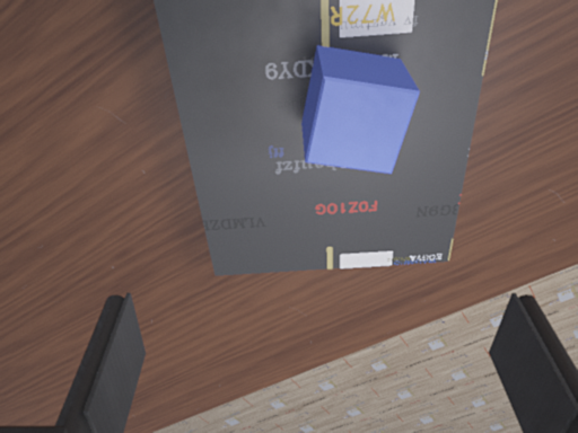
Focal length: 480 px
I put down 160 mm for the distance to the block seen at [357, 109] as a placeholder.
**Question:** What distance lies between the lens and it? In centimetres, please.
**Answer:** The depth is 16.5 centimetres.

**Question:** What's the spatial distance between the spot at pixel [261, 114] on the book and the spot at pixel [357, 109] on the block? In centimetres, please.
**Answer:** roughly 5.1 centimetres

